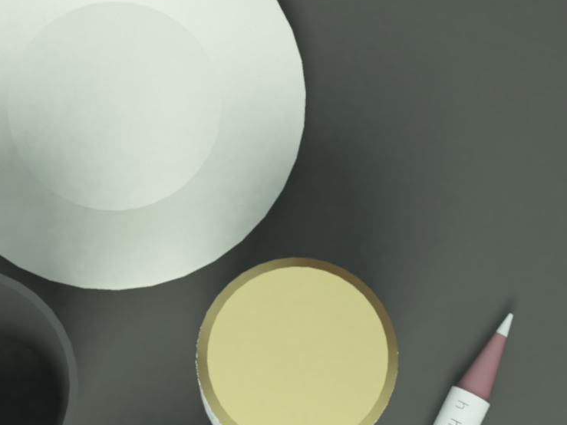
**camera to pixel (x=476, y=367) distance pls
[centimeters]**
82.9 centimeters

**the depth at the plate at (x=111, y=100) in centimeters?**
85.1 centimeters

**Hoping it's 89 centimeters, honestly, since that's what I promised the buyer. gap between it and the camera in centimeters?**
85.1 centimeters

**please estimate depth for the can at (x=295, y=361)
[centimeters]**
73 centimeters

